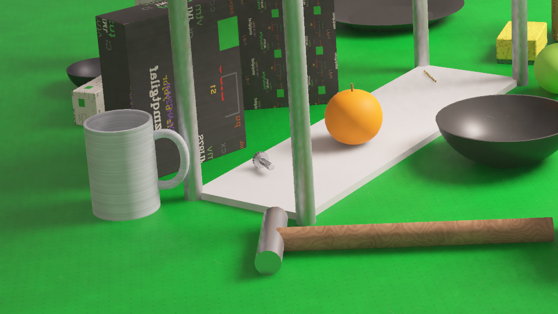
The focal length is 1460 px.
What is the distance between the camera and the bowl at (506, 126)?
1.77 m
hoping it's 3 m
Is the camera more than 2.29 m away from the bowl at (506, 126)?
nope
